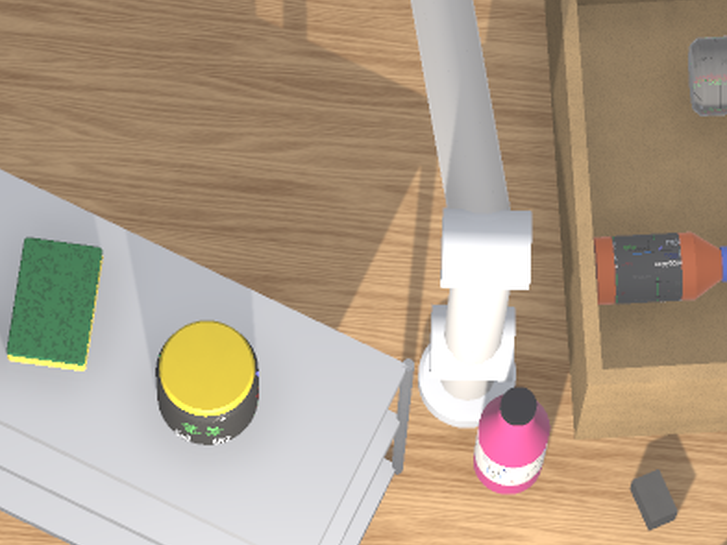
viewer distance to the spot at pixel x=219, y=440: 483 centimetres
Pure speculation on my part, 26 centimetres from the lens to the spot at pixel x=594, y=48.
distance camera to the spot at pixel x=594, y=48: 536 centimetres
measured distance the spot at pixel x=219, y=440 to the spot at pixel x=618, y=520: 55 centimetres
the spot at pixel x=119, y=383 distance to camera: 486 centimetres
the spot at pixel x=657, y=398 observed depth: 513 centimetres
